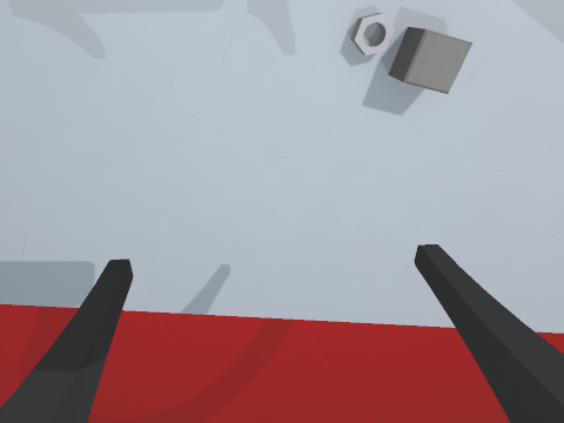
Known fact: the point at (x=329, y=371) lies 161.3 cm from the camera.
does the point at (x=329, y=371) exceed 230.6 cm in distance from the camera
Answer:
No.
